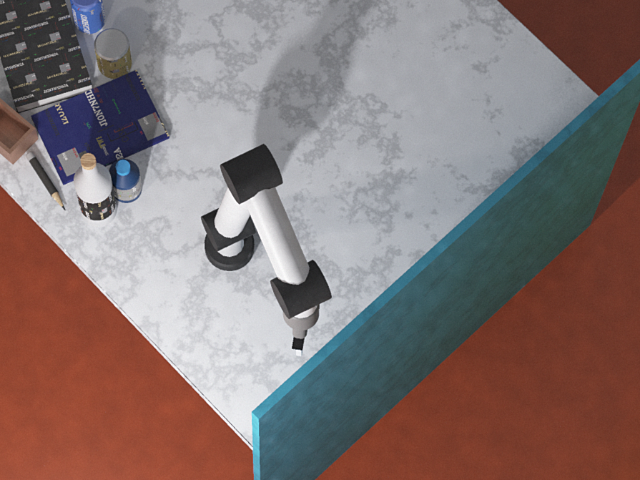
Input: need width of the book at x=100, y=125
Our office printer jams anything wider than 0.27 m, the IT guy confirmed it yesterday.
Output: Approximately 0.17 m.
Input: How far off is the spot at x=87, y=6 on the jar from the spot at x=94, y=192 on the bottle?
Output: They're about 0.44 m apart.
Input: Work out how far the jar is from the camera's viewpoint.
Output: It's 4.9 m away.
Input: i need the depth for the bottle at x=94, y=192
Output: The camera is 4.7 m from the bottle at x=94, y=192.
